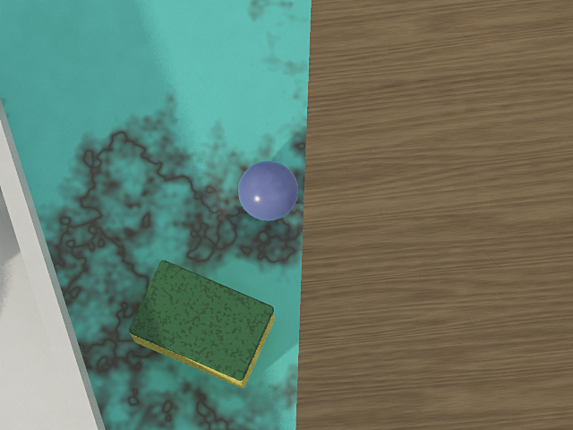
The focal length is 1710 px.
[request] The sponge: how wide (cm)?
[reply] 5.9 centimeters
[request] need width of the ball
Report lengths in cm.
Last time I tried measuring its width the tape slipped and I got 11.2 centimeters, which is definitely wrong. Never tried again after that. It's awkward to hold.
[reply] 4.2 centimeters
